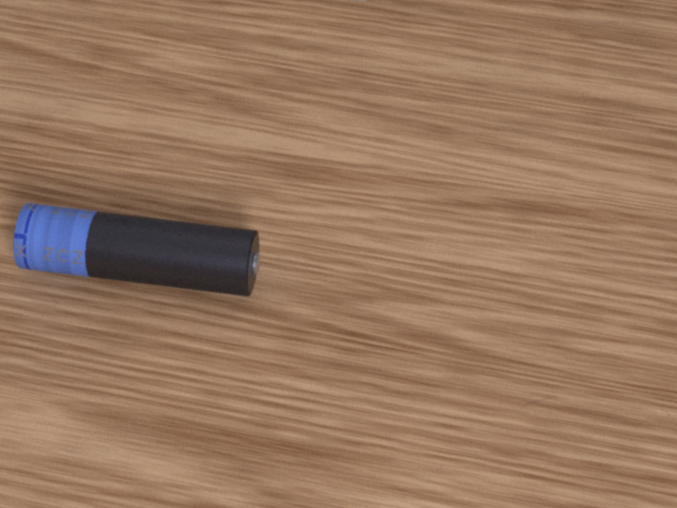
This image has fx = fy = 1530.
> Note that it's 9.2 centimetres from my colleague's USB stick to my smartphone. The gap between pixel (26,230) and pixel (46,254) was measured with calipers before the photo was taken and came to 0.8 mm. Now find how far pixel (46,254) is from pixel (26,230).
Roughly 0.8 centimetres. The 0.8 mm figure must have the wrong number or unit.
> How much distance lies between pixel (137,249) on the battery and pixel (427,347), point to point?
Roughly 8.2 centimetres.
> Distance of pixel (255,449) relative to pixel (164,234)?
Roughly 6.6 centimetres.
